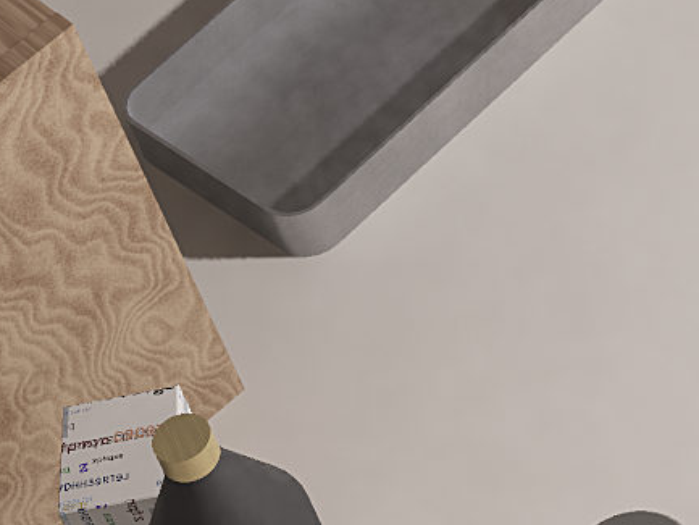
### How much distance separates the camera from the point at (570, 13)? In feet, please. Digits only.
7.9

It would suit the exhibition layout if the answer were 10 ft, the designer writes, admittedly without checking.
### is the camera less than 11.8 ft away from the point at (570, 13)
yes

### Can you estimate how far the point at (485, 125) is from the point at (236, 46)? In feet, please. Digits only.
0.6

